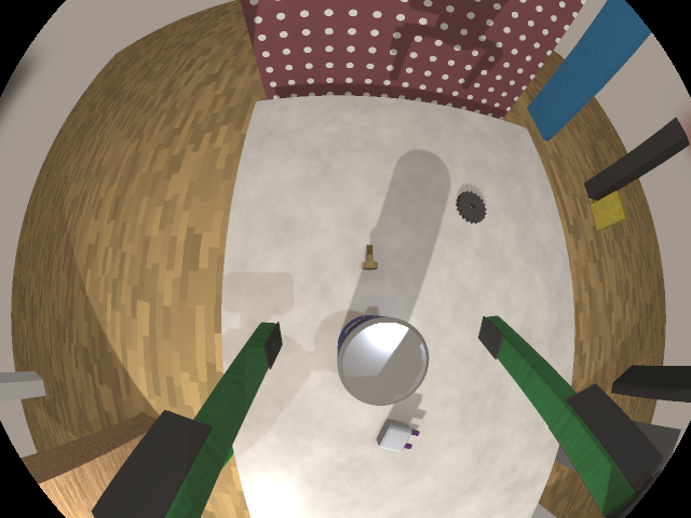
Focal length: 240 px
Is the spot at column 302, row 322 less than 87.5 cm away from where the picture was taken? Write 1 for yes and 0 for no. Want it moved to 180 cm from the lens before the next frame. 1
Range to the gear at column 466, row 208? around 31 cm
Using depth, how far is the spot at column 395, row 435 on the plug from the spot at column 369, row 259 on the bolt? around 22.1 cm
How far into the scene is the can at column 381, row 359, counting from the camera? around 16.8 cm
